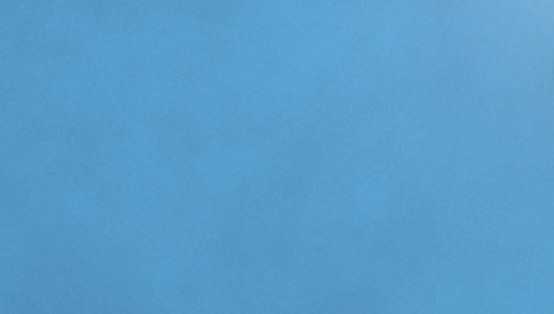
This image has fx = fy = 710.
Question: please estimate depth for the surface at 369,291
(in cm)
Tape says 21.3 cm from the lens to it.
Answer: 21.3 cm

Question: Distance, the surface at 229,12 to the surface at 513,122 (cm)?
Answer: approx. 8.8 cm

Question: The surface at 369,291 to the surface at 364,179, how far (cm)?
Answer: approx. 3.4 cm

